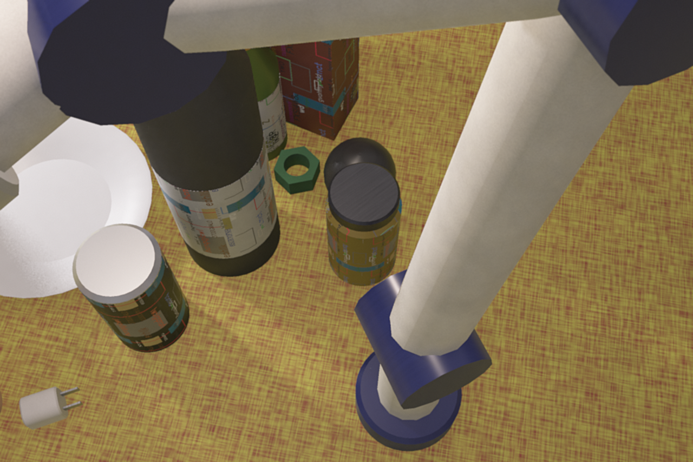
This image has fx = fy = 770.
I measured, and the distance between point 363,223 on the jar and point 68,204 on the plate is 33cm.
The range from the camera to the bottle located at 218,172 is 57.6cm.
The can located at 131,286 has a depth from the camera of 59.6cm.
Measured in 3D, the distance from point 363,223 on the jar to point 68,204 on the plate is 33cm.
